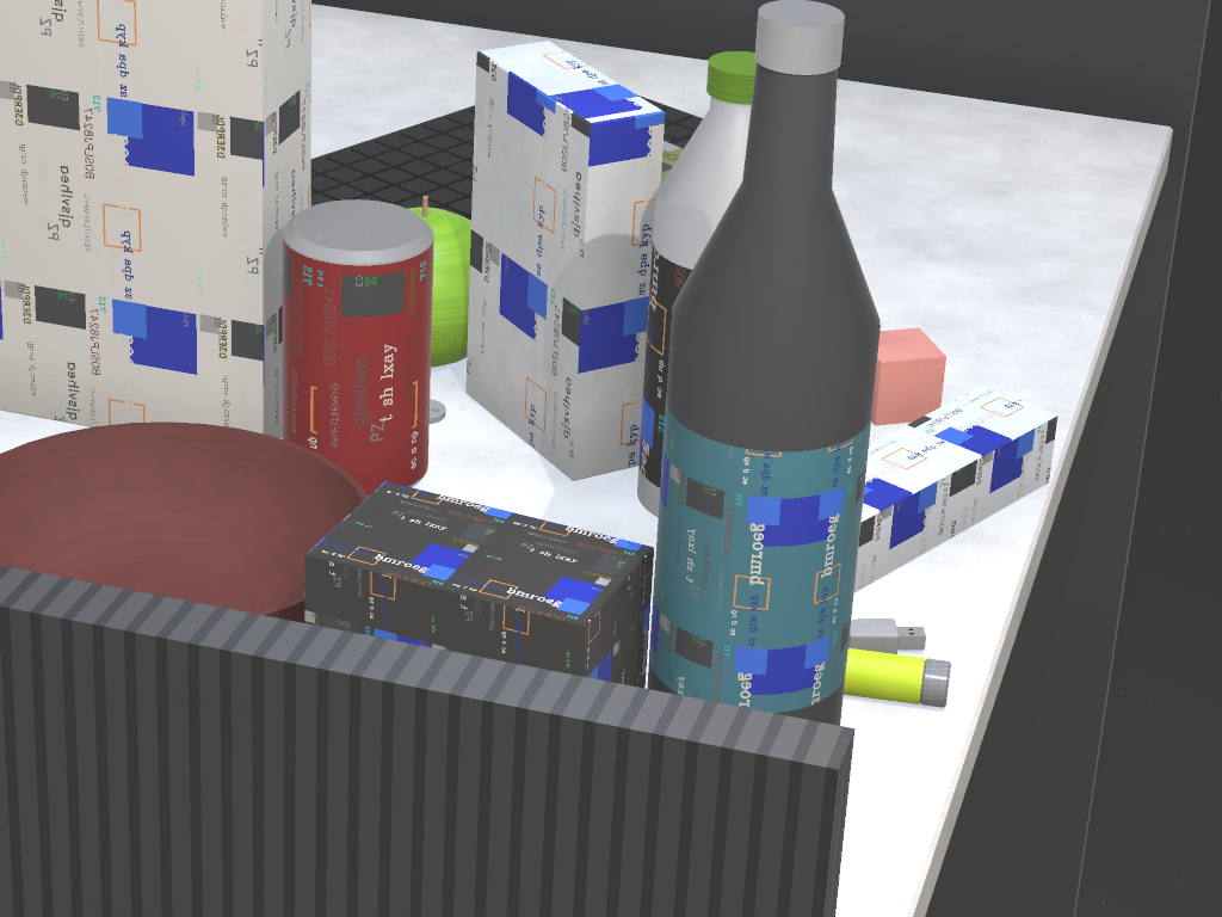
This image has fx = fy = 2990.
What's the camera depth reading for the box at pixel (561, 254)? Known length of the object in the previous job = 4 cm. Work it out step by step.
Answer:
True size ~ 18.8 cm
Opposite edges: (558, 468), (571, 55)
Size in the image = sqrt((571 - 558)**2 + (468 - 55)**2) = 413 px
Depth = focal length * true size / size in the image = 2990 * 18.8 / 413 = 136.1 cm
